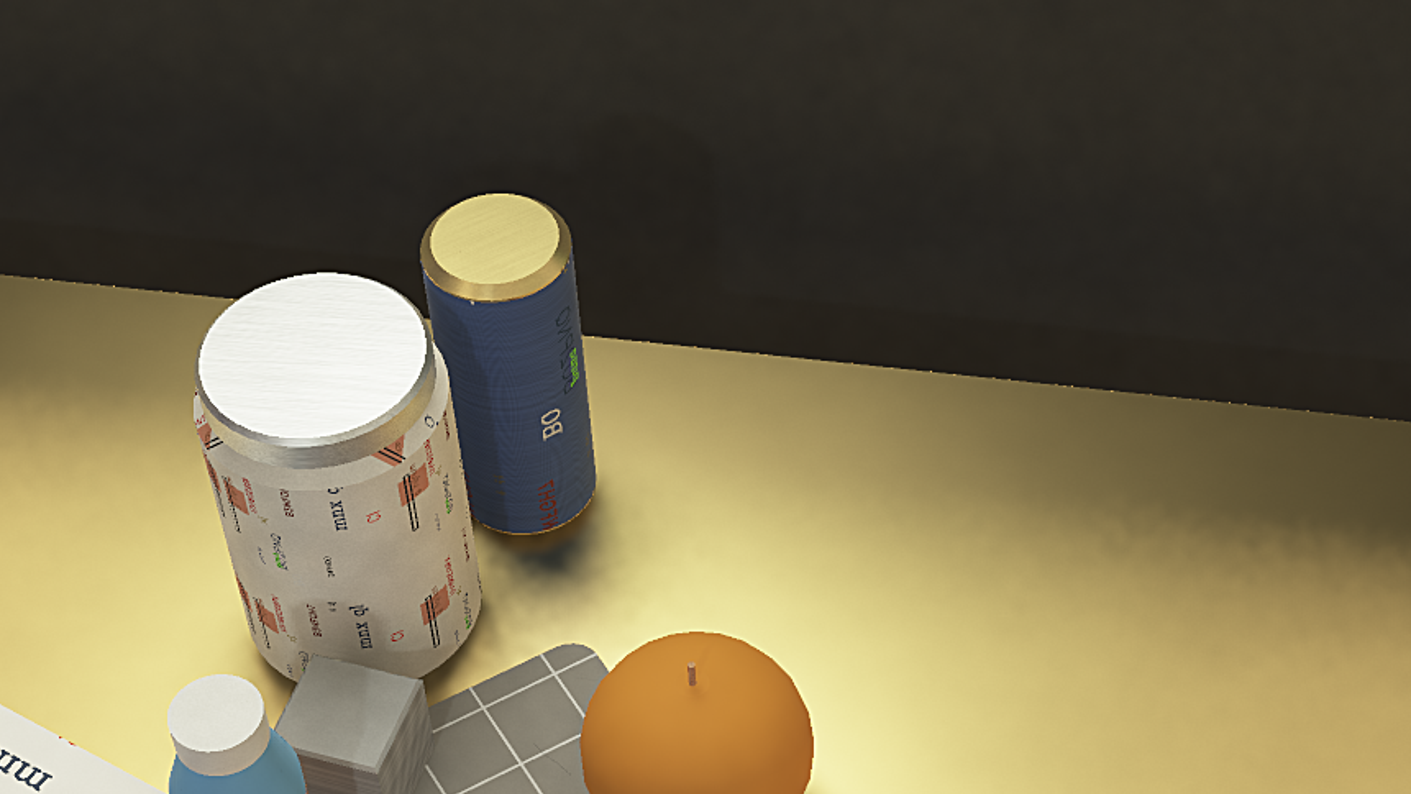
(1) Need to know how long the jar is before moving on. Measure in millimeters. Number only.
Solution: 140
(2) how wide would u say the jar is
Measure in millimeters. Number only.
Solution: 84
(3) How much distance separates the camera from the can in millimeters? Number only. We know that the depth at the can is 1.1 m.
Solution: 1100
